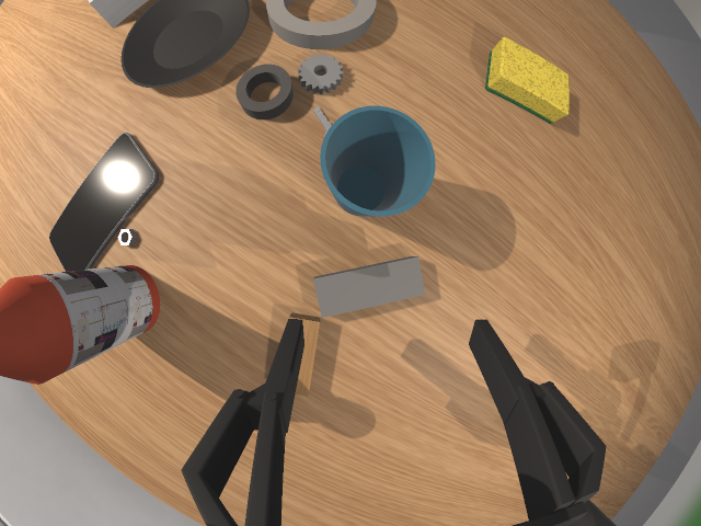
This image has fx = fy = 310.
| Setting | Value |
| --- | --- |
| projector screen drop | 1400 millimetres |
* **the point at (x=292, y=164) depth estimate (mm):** 261
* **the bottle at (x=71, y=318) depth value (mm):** 135
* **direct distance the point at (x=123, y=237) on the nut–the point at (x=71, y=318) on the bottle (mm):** 135
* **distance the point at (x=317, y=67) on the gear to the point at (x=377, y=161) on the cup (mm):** 113
